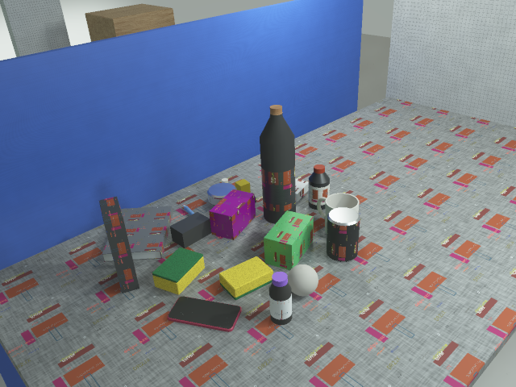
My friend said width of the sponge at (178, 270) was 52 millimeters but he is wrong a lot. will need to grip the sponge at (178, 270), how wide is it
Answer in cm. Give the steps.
Distance ≈ 106.6 cm
Edge pixels: (167, 259), (190, 282)
Span in pixels = √((190 − 167)² + (282 − 259)²) = 33 px
Focal length ≈ 470 px
Real span = distance × span in pixels / focal length = 106.6 × 33 / 470 = 7.5 cm
